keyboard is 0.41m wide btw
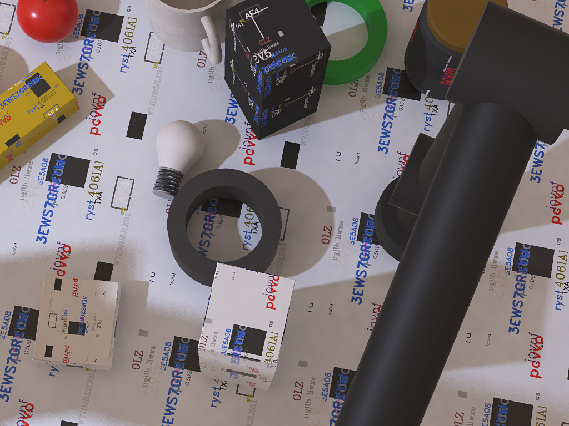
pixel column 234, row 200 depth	1.29m
